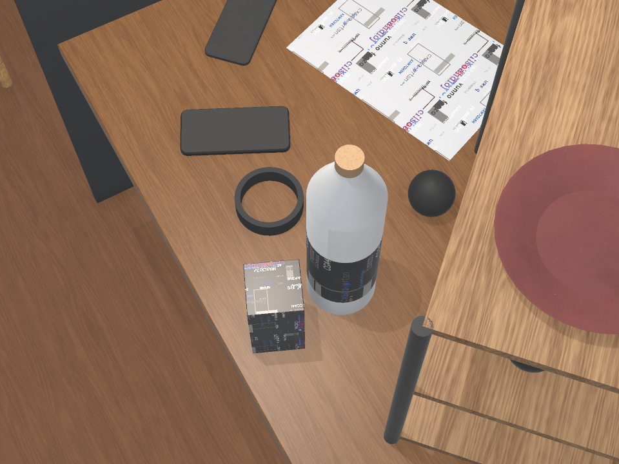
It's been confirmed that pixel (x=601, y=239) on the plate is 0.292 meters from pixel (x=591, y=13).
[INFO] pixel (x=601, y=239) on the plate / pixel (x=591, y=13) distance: 0.292 meters
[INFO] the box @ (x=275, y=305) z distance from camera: 1.231 meters
